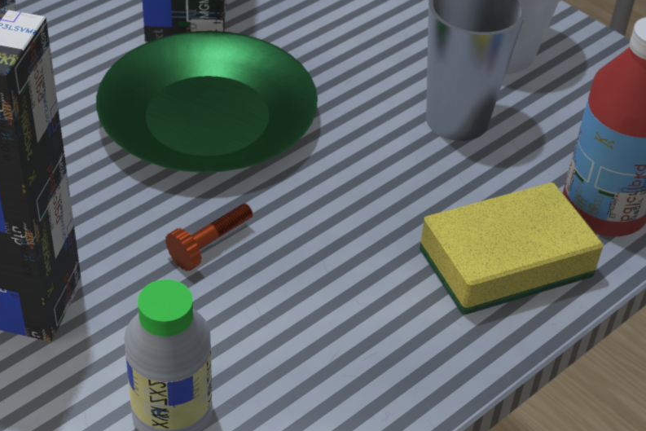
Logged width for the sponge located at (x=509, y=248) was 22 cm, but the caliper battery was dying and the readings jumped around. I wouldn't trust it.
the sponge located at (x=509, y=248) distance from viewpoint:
77 cm
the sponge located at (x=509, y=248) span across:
7 cm
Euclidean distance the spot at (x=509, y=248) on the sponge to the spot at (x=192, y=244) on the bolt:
20.8 cm
